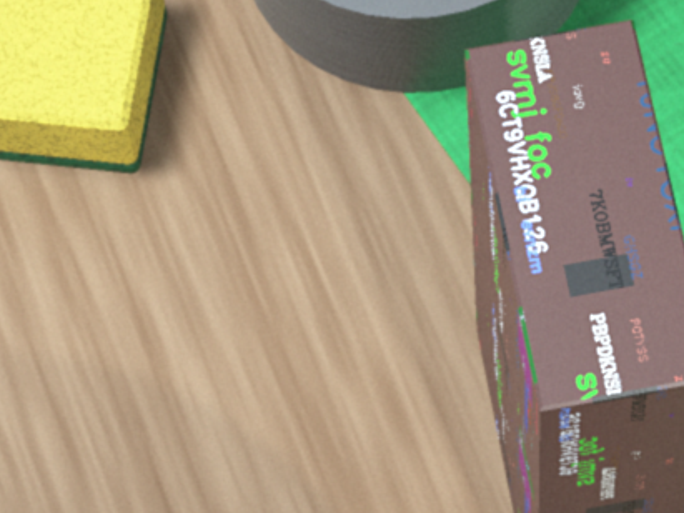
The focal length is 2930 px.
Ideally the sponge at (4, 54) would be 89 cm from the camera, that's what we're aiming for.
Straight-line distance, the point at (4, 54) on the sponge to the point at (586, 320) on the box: 26 cm.
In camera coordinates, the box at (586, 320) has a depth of 66 cm.
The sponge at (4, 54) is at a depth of 86 cm.
